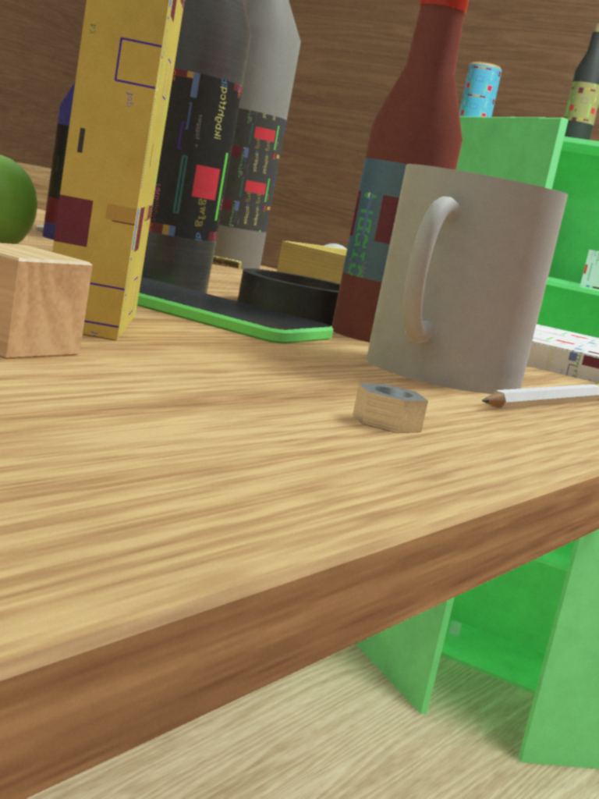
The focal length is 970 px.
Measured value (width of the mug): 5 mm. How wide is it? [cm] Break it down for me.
5 mm can't be right, so I'll go by the picture.
Distance from the camera ≈ 53.4 cm
Edges: (386, 264), (542, 296)
Size in pixels = sqrt((542 - 386)^2 + (296 - 264)^2) = 159 px
Physical size = distance from the camera * size in pixels / focal length = 53.4 * 159 / 970 = 8.8 cm
